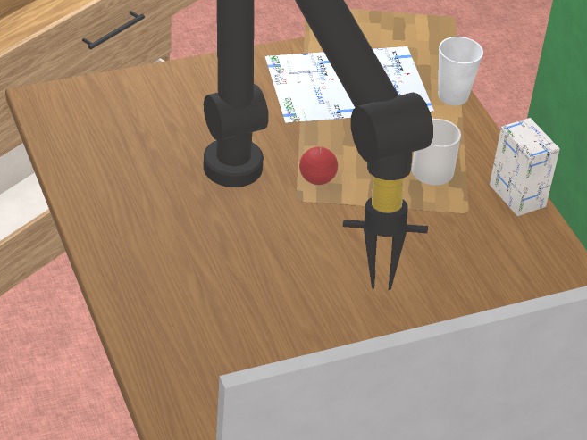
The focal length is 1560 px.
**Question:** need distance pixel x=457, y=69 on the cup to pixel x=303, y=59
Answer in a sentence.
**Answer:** I get 0.33m.

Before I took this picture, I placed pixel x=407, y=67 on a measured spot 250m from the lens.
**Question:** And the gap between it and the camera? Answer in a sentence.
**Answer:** That 250m doesn't fit this picture. I'd estimate 3.15m.

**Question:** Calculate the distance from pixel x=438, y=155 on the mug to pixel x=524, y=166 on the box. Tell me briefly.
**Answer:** Just about 0.16m.

